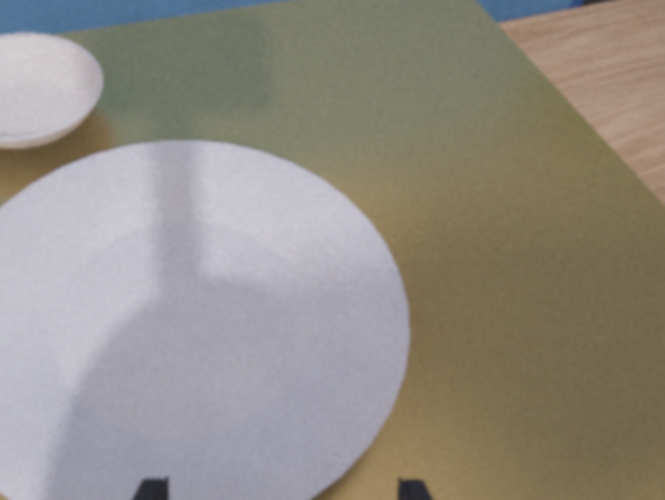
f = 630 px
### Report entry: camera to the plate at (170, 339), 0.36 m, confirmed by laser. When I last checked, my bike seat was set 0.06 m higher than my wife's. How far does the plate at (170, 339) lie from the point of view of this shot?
0.36 m

